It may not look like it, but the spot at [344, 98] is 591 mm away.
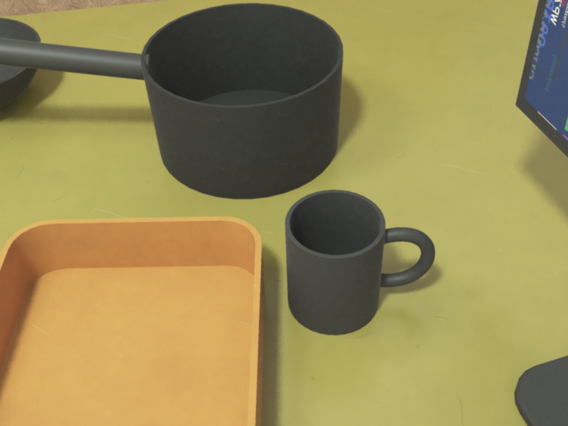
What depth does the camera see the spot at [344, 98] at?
591 mm.

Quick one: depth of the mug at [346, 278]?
385 mm.

